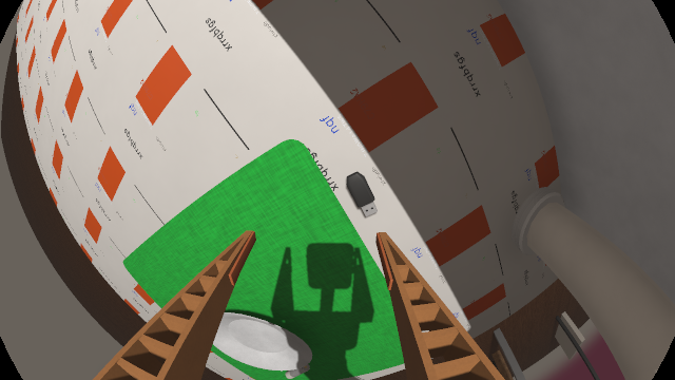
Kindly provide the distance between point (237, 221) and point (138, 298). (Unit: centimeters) 35.2 centimetres
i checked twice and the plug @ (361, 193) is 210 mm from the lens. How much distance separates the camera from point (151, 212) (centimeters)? 23.4 centimetres
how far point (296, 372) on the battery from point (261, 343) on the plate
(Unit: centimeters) 10.2 centimetres
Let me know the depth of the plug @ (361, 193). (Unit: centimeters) 21 centimetres
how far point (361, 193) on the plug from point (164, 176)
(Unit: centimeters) 22.7 centimetres
